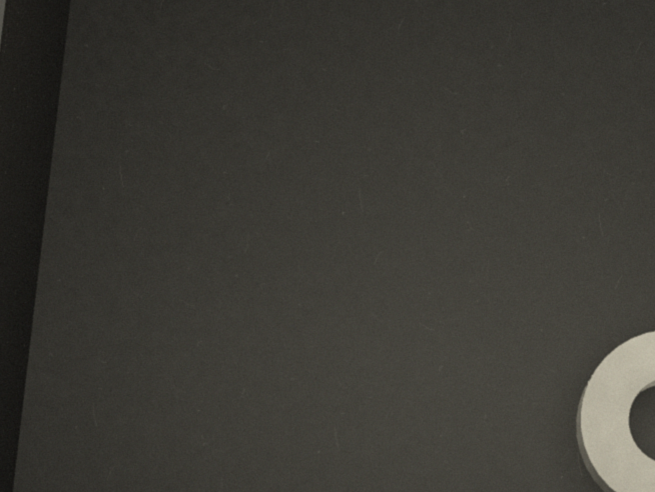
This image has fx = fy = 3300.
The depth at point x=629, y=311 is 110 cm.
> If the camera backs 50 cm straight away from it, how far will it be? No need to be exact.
160 cm
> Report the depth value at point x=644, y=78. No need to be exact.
111 cm
